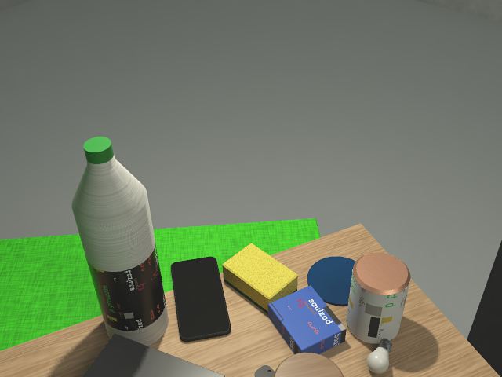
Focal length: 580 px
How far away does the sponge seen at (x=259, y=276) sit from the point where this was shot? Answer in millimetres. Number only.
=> 849
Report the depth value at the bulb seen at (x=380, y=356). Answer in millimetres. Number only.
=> 751
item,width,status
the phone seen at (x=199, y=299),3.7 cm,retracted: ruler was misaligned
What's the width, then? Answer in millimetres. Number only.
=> 72
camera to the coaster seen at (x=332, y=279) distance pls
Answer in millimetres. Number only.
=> 887
